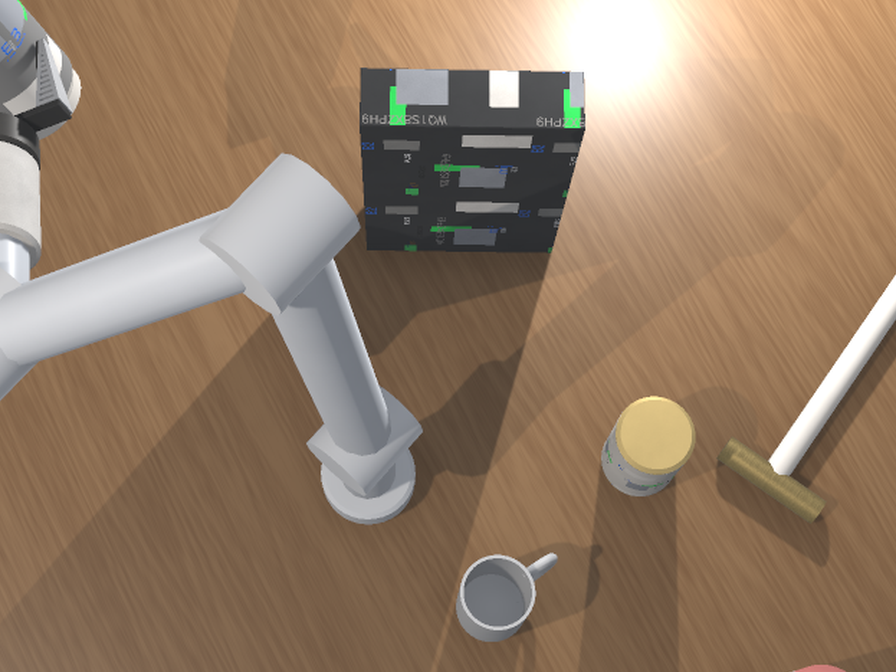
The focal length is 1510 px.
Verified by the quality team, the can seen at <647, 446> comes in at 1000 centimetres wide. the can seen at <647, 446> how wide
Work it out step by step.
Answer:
1000 centimetres can't be right, so I'll go by the picture.
Depth: about 138.0 cm
Edge pixels: (615, 425), (679, 467)
Apparent size = sqrt((679 - 615)^2 + (467 - 425)^2) = 77 px
Real size = depth * apparent size / focal length = 138.0 * 77 / 1510 = 7.0 cm
